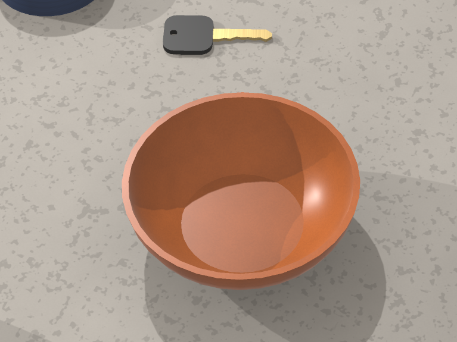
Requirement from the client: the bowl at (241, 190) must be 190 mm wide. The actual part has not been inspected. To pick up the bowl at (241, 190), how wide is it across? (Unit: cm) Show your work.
Depth ≈ 64.5 cm
Edges: (122, 182), (358, 199)
Size in the image = √((358 - 122)² + (199 - 182)²) = 237 px
Focal length ≈ 1450 px
Physical size = depth × size in the image / focal length = 64.5 × 237 / 1450 = 10.5 cm
